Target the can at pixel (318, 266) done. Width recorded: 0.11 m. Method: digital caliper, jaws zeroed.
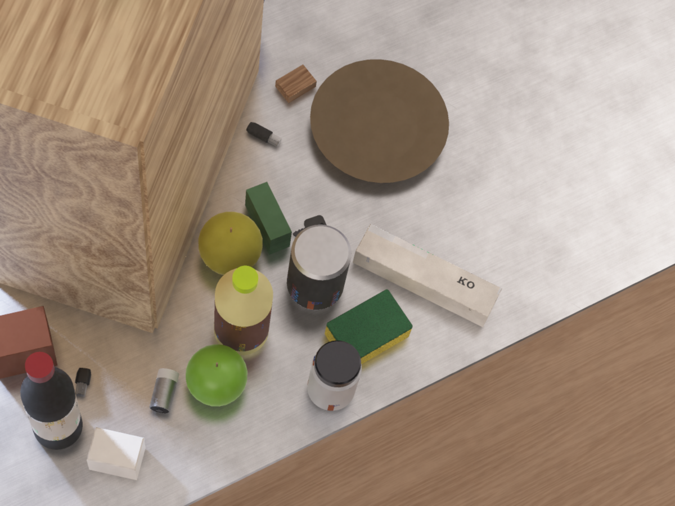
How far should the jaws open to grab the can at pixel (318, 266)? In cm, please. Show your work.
True size = 11.0 cm (from the question)
So the width is 11.0 cm.
